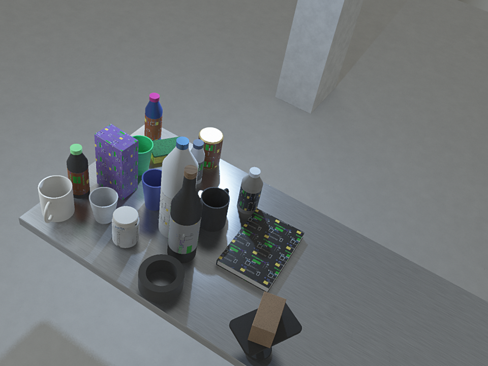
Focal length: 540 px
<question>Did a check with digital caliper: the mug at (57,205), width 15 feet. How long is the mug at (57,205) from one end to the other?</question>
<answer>0.4 feet.</answer>
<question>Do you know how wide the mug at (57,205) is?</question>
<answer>Roughly 0.3 feet. The 15 feet figure must have the wrong number or unit.</answer>
